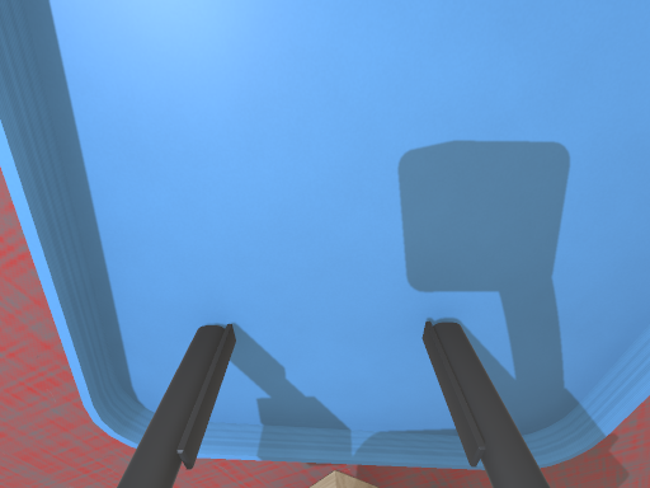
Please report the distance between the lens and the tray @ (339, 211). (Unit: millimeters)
about 88 mm
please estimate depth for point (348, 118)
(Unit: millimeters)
about 76 mm
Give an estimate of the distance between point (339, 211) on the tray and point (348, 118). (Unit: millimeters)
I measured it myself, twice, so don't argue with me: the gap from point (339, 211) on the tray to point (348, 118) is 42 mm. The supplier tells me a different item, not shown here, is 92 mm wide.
42 mm
